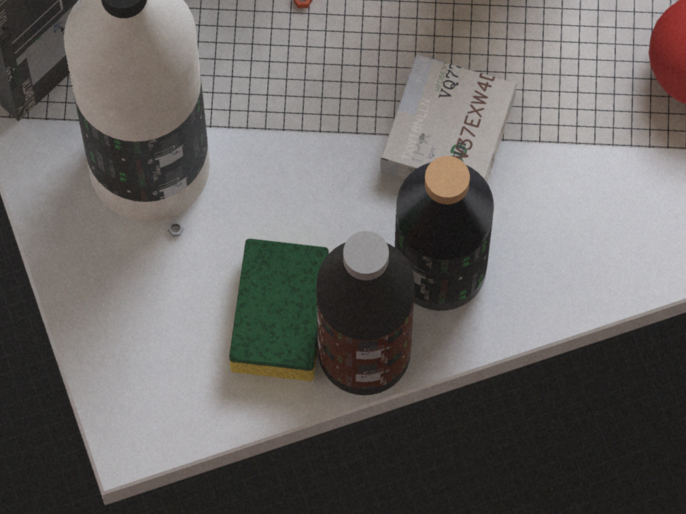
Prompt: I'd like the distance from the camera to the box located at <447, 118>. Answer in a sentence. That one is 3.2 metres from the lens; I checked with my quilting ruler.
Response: The box located at <447, 118> has a depth from the camera of 3.2 metres.

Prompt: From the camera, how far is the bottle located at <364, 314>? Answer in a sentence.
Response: The camera depth at the bottle located at <364, 314> is 2.95 metres.

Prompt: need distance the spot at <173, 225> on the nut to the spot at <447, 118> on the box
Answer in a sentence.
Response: Between the spot at <173, 225> on the nut and the spot at <447, 118> on the box, the distance is 0.28 metres.

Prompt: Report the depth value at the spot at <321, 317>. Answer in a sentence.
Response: Measured from the camera, the spot at <321, 317> is 3.01 metres away.

